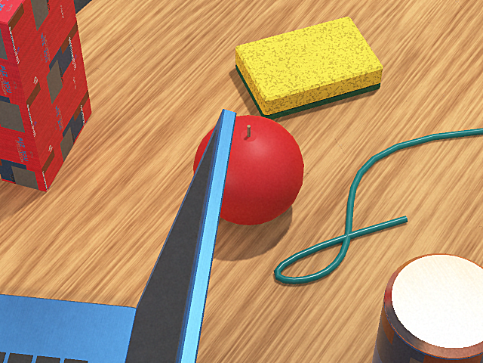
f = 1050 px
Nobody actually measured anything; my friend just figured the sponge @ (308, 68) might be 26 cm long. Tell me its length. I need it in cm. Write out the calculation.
Depth ≈ 88.2 cm
Endpoints: (245, 85), (370, 49)
Apparent size = √((370 - 245)² + (85 - 49)²) = 130 px
Physical size = depth × apparent size / focal length = 88.2 × 130 / 1050 = 10.9 cm
